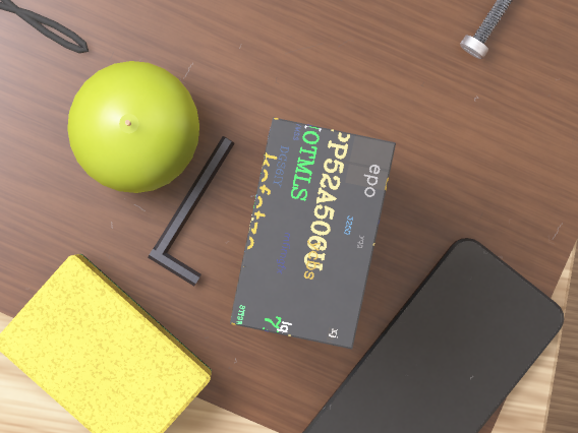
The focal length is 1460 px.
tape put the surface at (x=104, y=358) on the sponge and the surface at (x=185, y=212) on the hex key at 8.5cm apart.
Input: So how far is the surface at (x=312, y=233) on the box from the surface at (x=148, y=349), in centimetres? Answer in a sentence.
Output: The vector from the surface at (x=312, y=233) on the box to the surface at (x=148, y=349) has a length of 13.4 cm.
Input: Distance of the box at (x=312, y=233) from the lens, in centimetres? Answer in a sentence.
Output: The z-distance from the camera to the box at (x=312, y=233) is 61.4 cm.
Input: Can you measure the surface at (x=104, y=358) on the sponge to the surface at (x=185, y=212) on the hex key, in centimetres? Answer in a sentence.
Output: As the crow flies, the surface at (x=104, y=358) on the sponge to the surface at (x=185, y=212) on the hex key is 8.5 cm.
